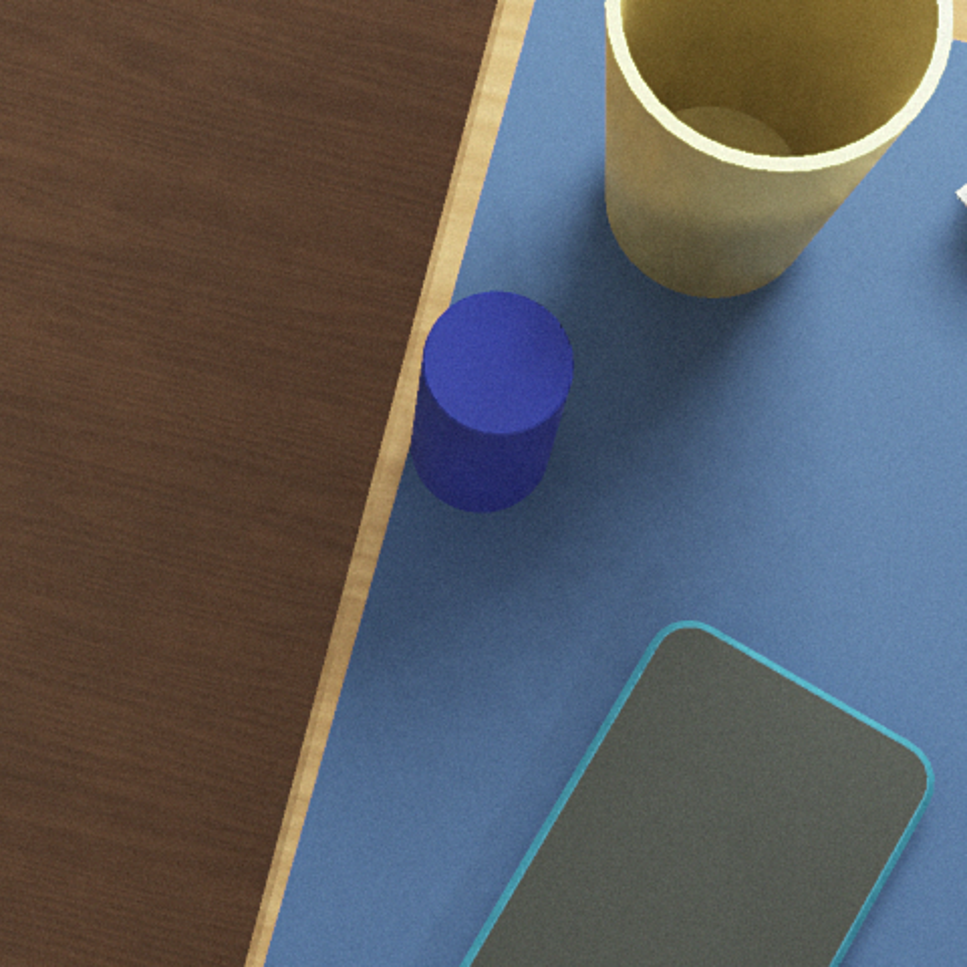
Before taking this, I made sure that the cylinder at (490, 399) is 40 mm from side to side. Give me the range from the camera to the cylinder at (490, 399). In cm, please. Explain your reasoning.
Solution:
Actual span ≈ 4.0 cm (your figure)
Endpoints: (418, 387), (560, 416)
Span in pixels = √((560 - 418)² + (416 - 387)²) = 145 px
Focal length ≈ 3180 px
Distance from the camera = focal length · actual span / span in pixels = 3180 · 4.0 / 145 = 87.7 cm
